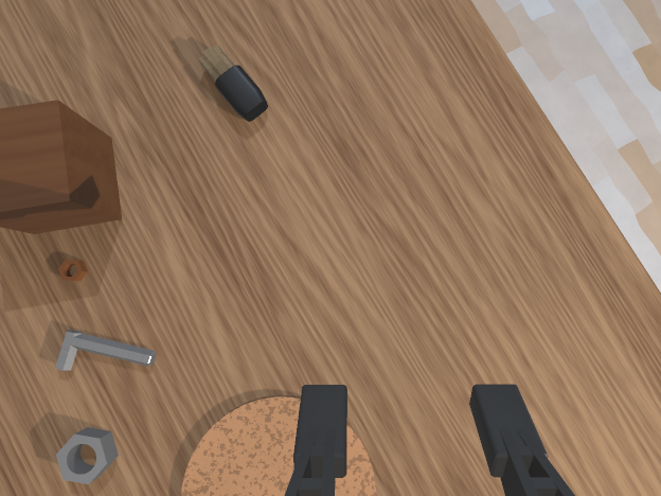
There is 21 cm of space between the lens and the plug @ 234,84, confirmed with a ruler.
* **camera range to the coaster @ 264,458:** 19.9 cm
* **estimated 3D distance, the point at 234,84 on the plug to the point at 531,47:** 86.4 cm
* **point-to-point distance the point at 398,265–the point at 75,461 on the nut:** 17.2 cm
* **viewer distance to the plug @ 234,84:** 21 cm
